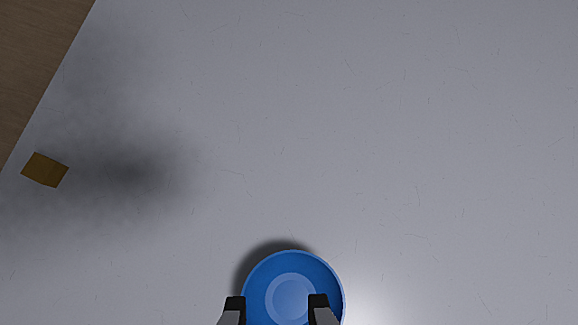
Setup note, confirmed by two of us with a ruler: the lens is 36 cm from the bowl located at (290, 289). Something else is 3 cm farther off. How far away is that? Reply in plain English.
That comes to 39 cm.
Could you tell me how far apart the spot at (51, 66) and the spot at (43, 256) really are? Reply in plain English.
I get 94.8 cm.
